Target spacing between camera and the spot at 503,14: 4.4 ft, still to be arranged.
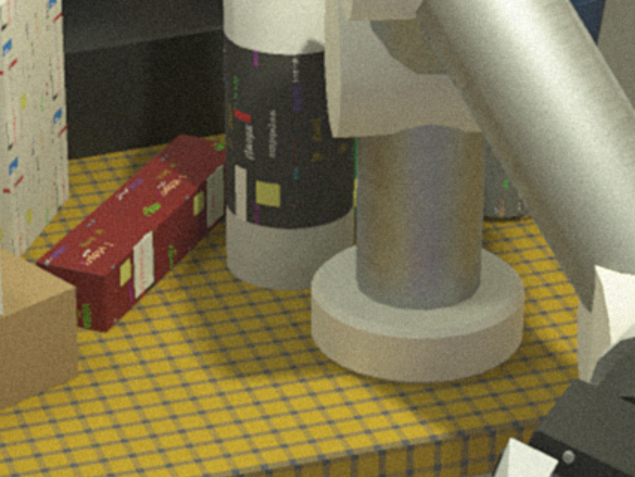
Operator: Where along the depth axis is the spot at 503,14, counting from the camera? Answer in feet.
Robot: 4.2
